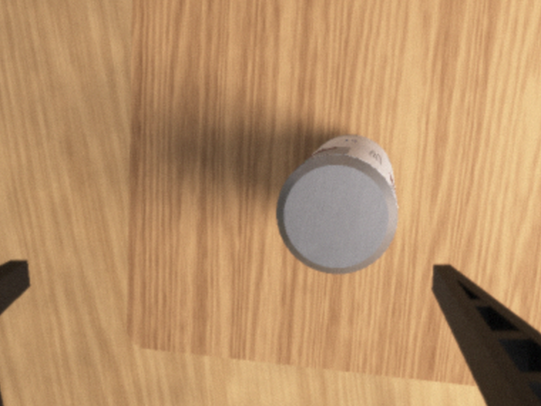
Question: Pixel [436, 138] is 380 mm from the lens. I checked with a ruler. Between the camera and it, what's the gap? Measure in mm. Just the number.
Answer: 380

